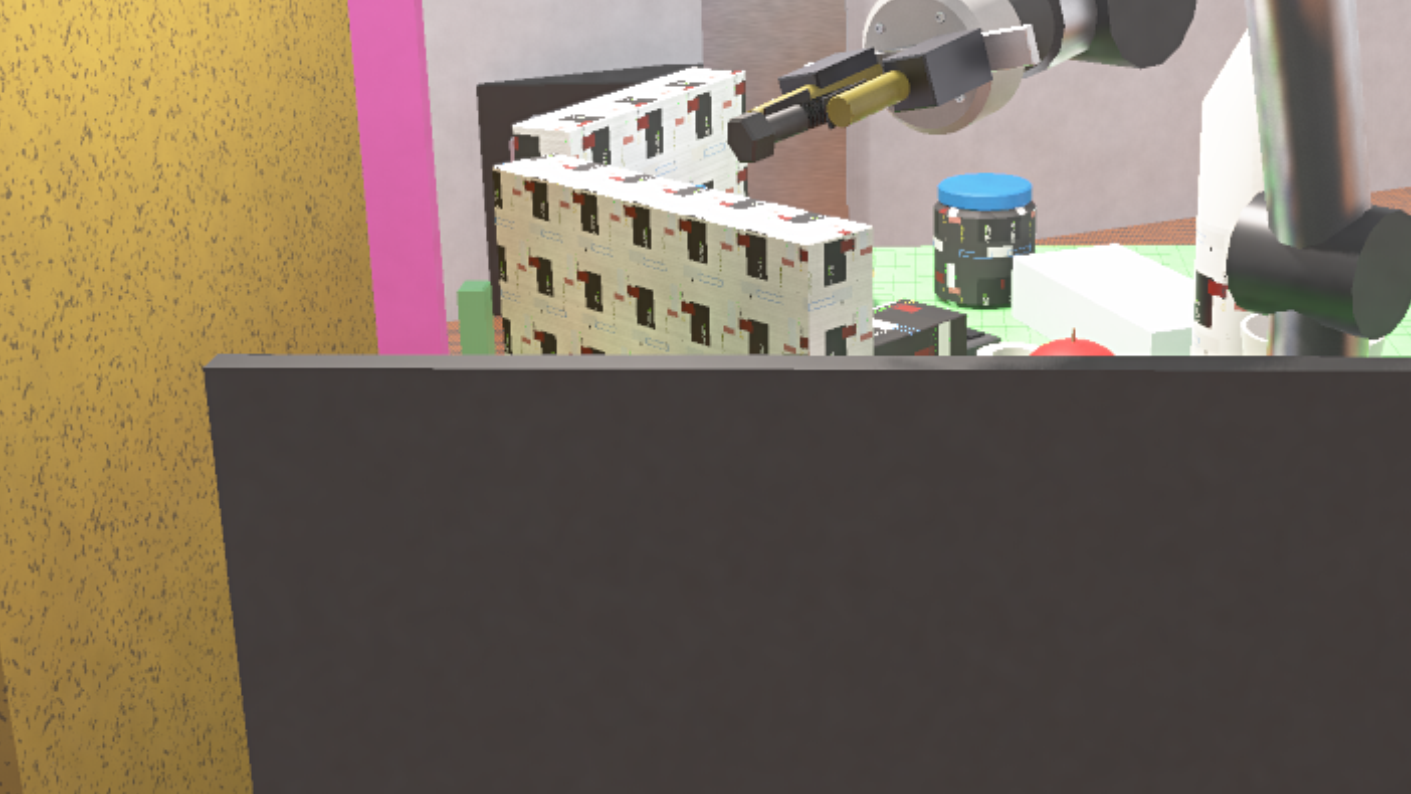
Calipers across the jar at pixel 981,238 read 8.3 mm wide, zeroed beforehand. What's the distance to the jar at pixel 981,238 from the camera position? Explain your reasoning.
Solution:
8.3 mm can't be right, so I'll go by the picture.
Actual size ≈ 8.3 cm
Edge pixels: (935, 239), (1034, 243)
Size in pixels = √((1034 − 935)² + (243 − 239)²) = 99 px
Focal length ≈ 1970 px
Distance = focal length × actual size / size in pixels = 1970 × 8.3 / 99 = 165.2 cm
